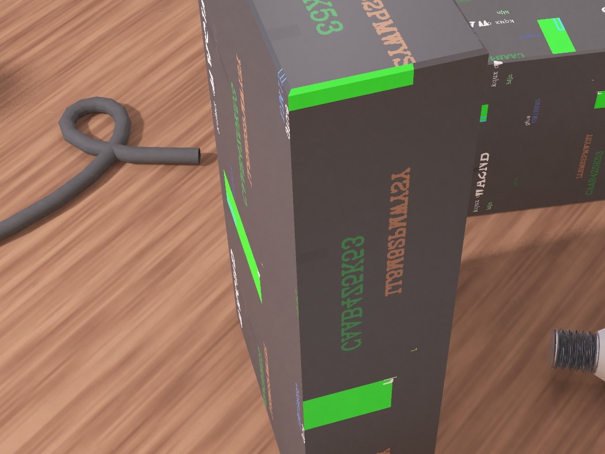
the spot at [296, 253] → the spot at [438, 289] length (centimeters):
4
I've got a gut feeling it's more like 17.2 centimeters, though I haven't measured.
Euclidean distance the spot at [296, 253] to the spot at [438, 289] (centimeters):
4
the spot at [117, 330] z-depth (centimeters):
36.7
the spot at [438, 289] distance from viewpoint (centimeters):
23.1
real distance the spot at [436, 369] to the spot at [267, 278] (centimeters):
4.7
